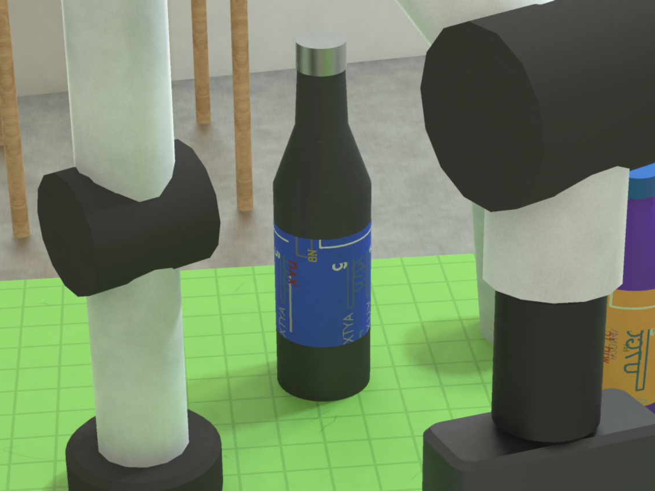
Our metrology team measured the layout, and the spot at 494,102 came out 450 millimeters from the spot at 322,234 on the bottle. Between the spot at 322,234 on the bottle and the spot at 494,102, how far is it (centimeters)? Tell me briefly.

45 centimeters

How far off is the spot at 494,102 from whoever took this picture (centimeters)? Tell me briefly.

59.1 centimeters from the camera.

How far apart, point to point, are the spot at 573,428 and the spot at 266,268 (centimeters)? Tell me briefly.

Straight line: 61.6 centimeters.

